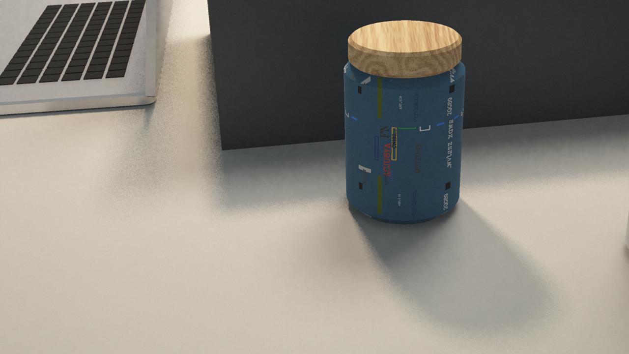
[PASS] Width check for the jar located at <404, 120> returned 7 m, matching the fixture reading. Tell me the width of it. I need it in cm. I think there's been a mix-up: it looks like 7 centimetres, not 7 m.
